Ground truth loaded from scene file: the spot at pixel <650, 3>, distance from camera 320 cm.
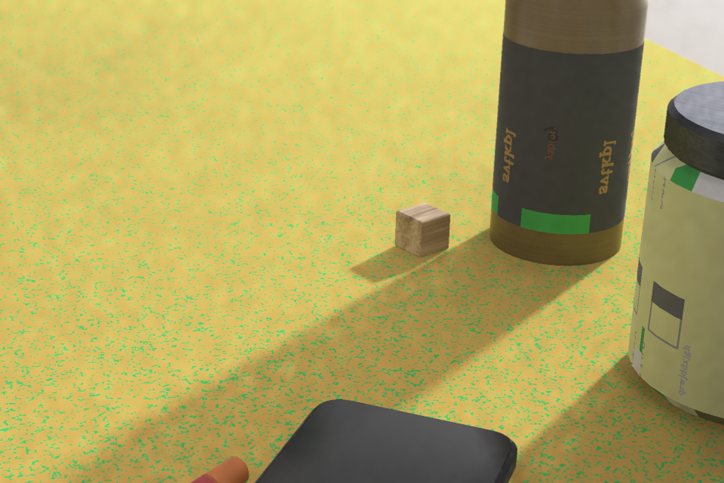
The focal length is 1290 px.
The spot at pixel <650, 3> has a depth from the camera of 320 cm.
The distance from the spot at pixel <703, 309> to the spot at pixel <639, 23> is 17.7 cm.
